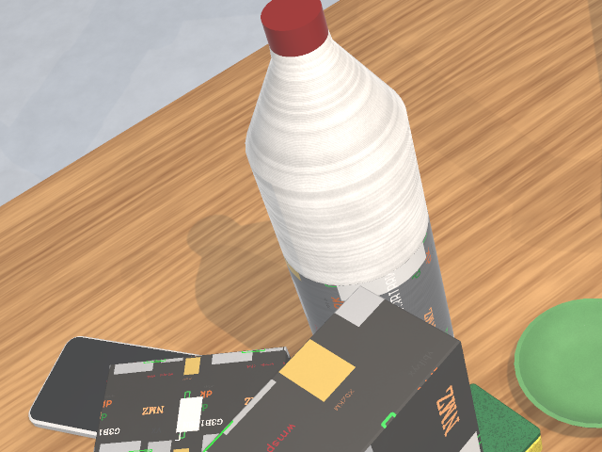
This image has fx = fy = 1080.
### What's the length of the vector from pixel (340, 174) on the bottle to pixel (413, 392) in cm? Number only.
16.4

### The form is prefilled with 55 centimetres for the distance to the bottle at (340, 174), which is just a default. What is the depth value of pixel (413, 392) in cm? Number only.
40.2

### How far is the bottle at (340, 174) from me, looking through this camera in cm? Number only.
53.9

